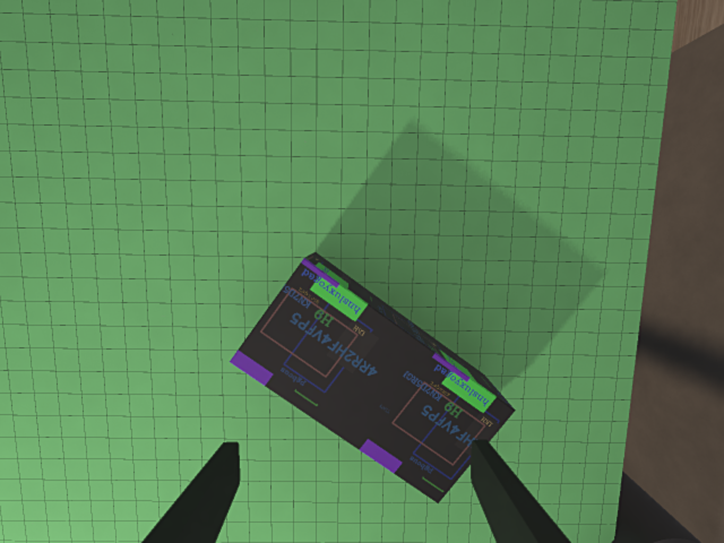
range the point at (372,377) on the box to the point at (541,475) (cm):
19
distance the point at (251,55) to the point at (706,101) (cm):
66.7
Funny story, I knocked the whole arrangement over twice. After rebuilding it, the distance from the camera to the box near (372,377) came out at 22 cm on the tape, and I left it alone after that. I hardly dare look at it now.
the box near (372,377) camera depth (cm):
22
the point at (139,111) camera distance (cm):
25.4
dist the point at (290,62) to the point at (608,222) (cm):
26.6
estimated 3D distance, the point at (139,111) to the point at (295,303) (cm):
18.7
